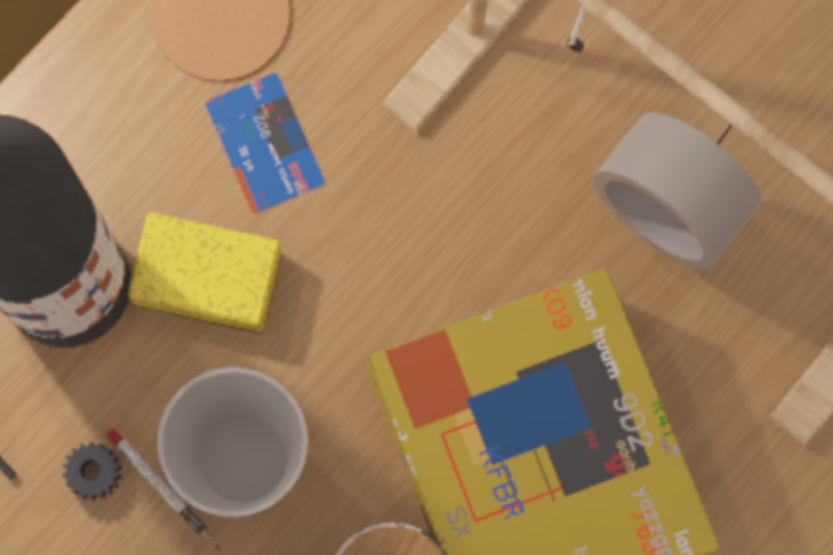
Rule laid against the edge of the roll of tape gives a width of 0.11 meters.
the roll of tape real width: 0.11 meters.
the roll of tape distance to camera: 1.265 meters.
